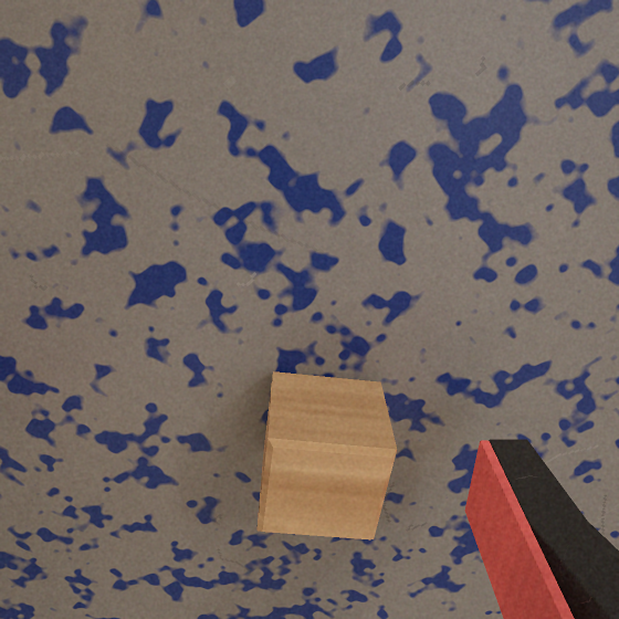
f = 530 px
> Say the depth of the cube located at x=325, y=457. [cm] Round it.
9 cm
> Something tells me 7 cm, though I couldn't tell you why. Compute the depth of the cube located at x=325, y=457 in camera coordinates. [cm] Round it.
9 cm
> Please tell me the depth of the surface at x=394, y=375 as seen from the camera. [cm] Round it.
10 cm
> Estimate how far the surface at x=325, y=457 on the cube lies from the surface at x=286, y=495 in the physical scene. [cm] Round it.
1 cm
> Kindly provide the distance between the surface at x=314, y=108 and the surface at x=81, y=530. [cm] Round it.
10 cm
